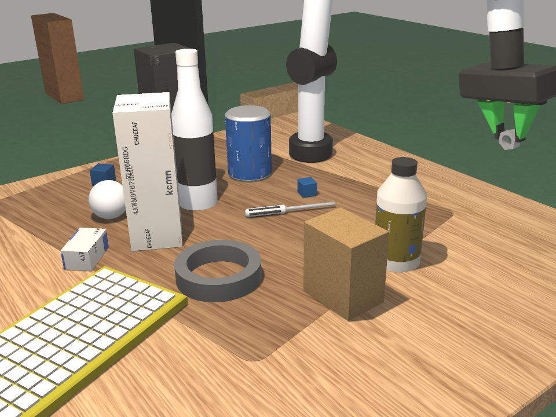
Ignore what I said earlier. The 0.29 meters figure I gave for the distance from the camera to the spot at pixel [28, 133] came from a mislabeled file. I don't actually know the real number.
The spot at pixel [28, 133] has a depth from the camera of 3.381 meters.
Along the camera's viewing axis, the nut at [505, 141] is 0.891 meters out.
